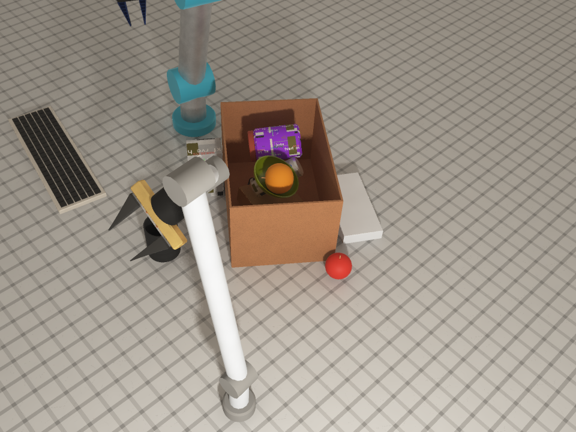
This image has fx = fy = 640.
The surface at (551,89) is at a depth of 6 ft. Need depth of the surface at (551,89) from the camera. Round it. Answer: 6 ft
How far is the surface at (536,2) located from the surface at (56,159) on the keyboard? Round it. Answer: 5 ft
